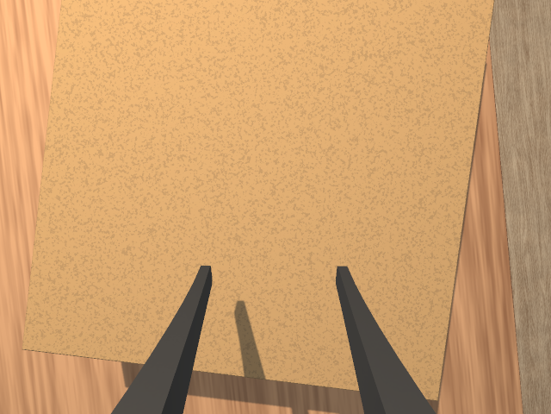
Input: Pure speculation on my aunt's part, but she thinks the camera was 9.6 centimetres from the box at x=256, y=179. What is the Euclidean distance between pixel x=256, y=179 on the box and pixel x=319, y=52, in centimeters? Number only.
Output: 7.2
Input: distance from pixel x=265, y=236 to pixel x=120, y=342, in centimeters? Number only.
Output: 9.3
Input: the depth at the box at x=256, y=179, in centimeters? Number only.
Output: 16.8
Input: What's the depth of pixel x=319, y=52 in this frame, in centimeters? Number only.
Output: 16.7
